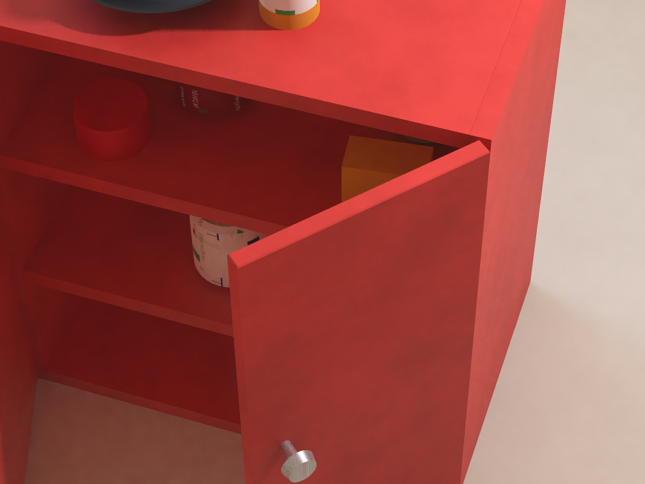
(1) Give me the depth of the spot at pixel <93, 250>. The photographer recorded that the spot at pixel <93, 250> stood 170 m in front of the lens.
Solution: It looks closer to 1.6 m, so I'd double-check that 170 m.
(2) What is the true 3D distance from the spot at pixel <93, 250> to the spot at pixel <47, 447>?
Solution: Just about 0.2 m.
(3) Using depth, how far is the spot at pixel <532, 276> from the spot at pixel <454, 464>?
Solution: I get 0.3 m.
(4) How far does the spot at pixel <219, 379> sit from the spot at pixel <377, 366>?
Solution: ~0.3 m
